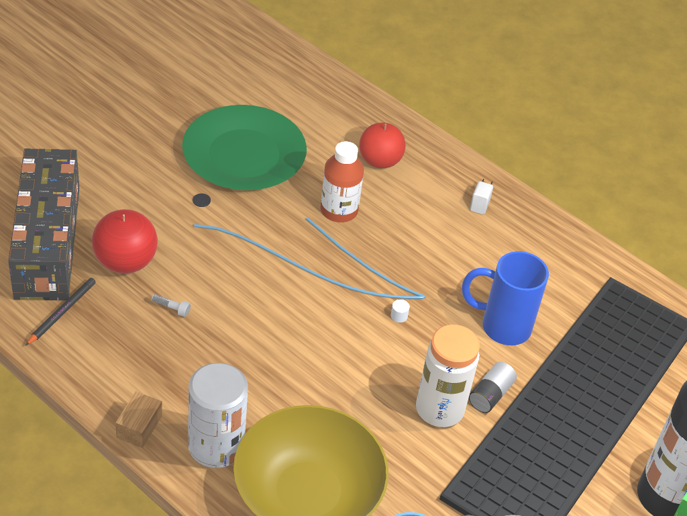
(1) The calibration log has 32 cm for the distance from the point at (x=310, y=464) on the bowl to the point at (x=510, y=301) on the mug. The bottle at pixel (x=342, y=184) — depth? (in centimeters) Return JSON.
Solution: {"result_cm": 179}
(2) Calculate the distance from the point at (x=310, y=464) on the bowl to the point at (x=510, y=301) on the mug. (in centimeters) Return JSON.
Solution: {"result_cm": 32}
